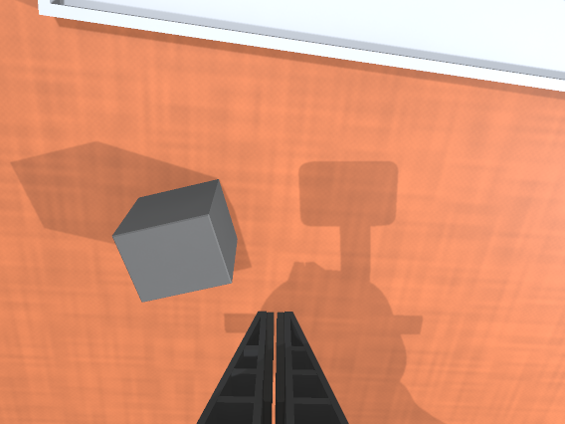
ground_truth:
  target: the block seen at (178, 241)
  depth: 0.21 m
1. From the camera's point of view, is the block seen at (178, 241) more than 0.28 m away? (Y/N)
N
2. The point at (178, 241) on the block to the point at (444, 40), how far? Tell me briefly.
I get 0.17 m.
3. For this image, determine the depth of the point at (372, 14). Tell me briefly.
0.21 m.
